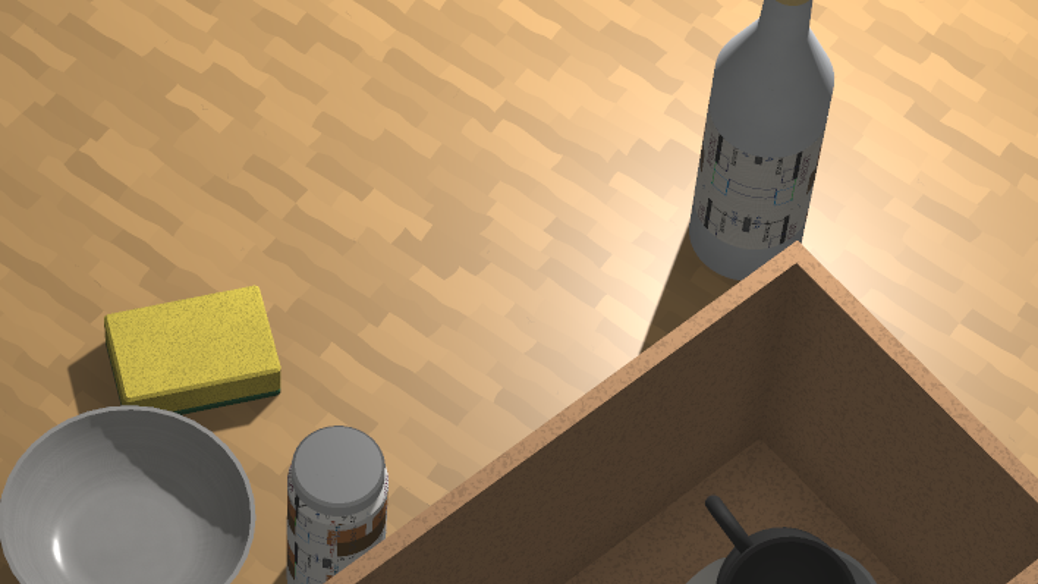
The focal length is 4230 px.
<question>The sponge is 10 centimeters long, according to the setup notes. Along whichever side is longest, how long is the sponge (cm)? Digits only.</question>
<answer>10</answer>
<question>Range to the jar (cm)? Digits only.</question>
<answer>246</answer>
